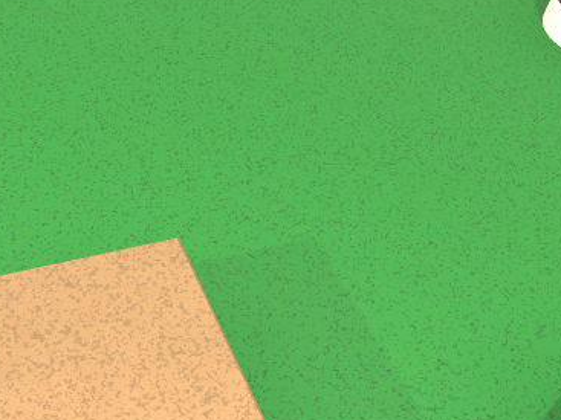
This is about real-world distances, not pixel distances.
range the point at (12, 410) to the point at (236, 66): 196 mm
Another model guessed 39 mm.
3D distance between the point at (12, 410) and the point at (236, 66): 196 mm
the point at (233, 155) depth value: 310 mm
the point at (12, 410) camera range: 188 mm
